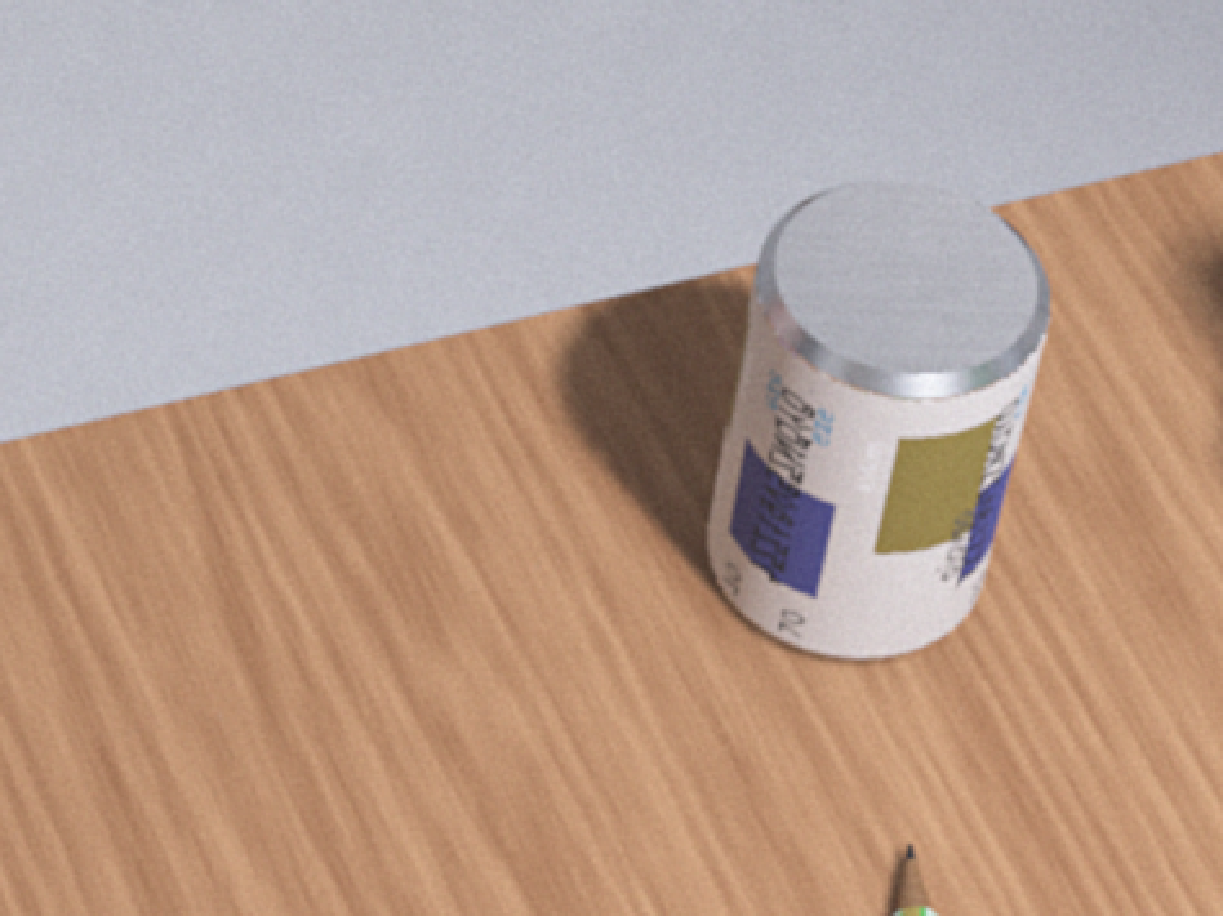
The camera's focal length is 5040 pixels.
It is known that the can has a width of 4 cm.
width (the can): 4 cm.
